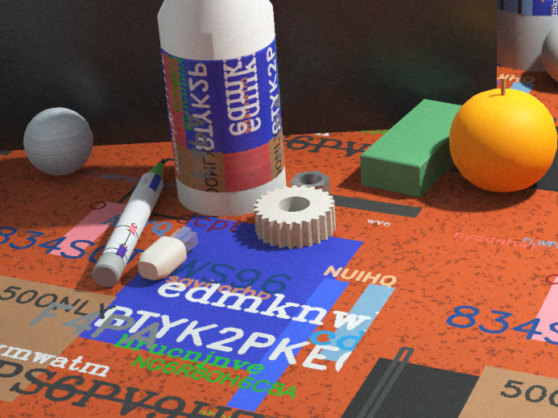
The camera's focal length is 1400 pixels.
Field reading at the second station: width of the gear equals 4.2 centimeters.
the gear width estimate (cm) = 4.2
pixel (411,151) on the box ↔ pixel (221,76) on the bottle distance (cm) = 12.3
